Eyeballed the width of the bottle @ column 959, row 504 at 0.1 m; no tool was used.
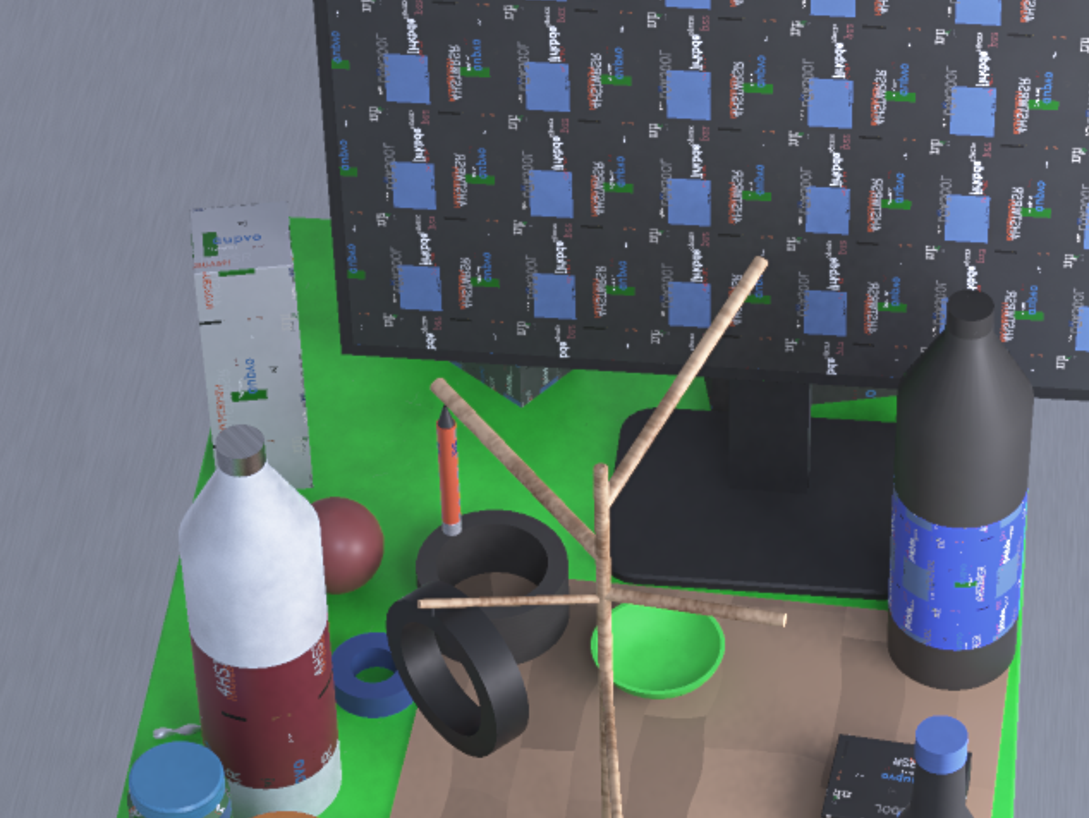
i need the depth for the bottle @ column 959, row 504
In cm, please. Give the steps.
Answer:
Actual size ≈ 8.6 cm
Edges: (894, 486), (1026, 492)
Size in pixels = sqrt((1026 - 894)^2 + (492 - 486)^2) = 132 px
Focal length ≈ 4330 px
Distance from the camera = focal length * actual size / size in pixels = 4330 * 8.6 / 132 = 282.1 cm
